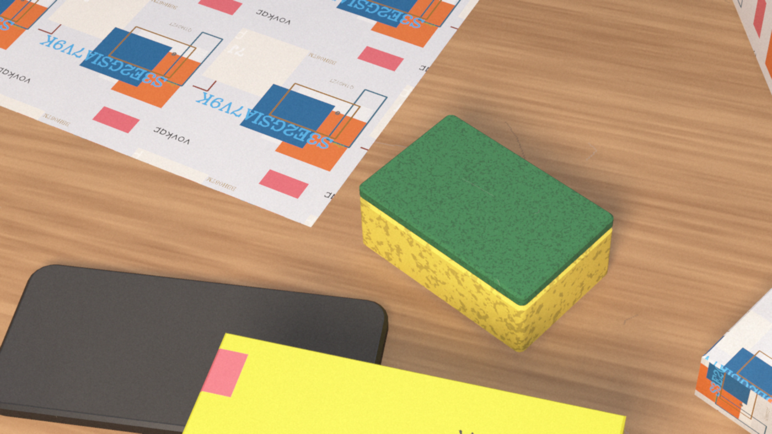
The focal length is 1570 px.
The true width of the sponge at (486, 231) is 2.6 inches.
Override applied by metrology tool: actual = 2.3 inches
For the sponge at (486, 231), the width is 2.3 inches.
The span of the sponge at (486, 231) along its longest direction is 3.3 inches.
